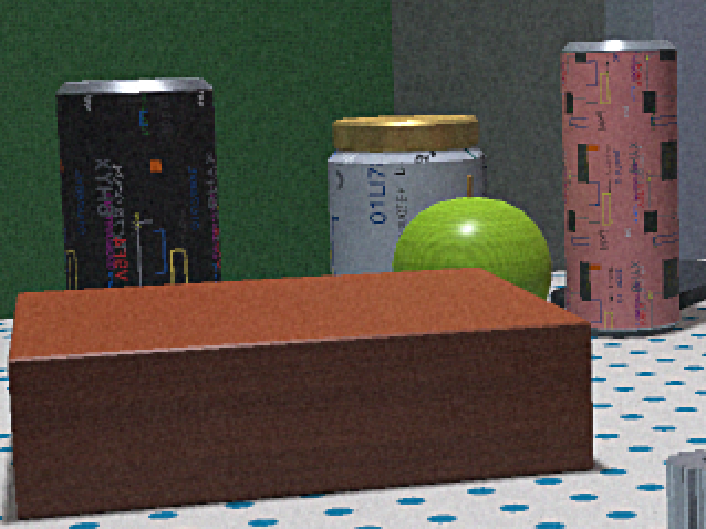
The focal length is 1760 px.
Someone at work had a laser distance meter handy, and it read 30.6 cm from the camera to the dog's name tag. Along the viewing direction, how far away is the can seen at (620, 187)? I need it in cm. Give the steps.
Real size ≈ 13.2 cm
Endpoints: (618, 43), (623, 337)
Size in pixels = √((623 − 618)² + (337 − 43)²) = 294 px
Depth = focal length × real size / size in pixels = 1760 × 13.2 / 294 = 79.0 cm
